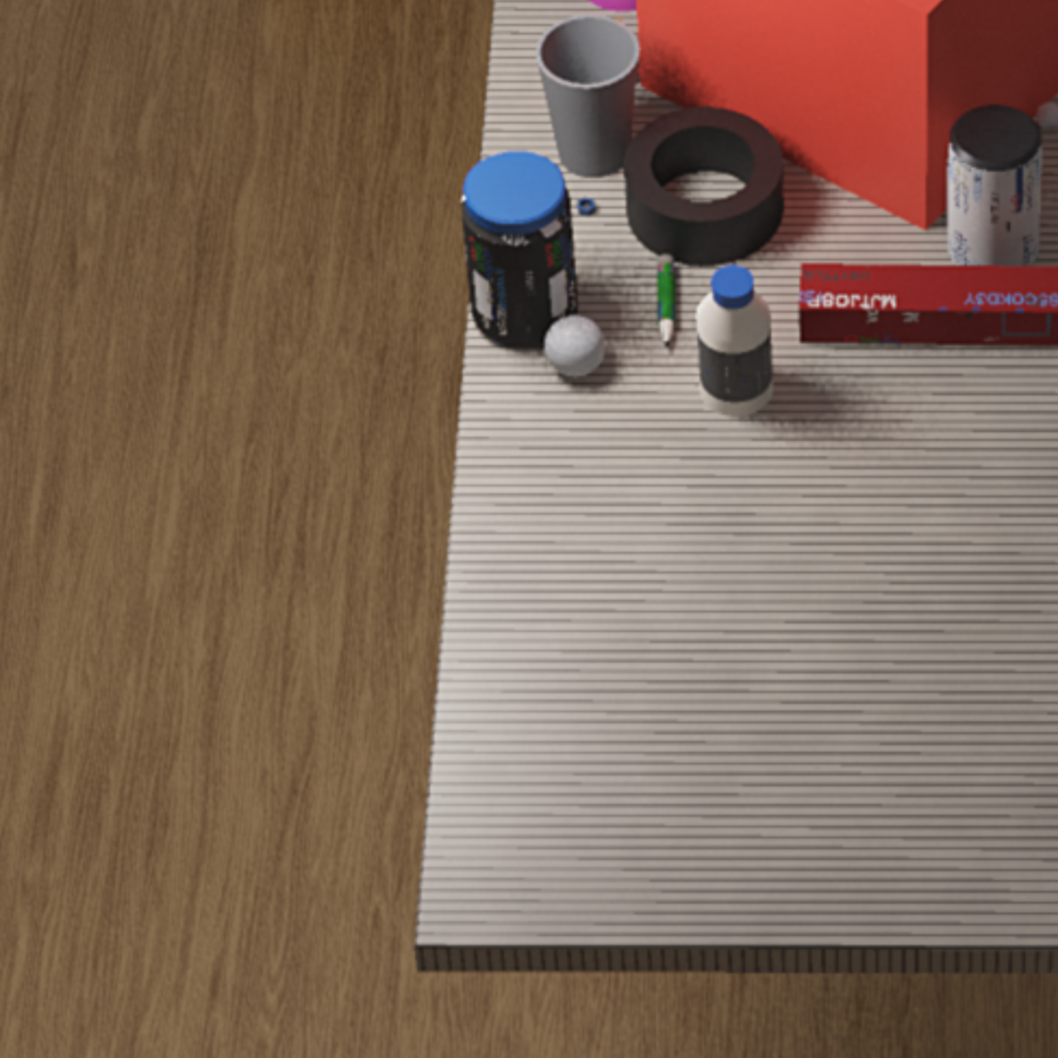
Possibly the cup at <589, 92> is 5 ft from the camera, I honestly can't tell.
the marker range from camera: 12 ft.
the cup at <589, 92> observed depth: 12 ft.
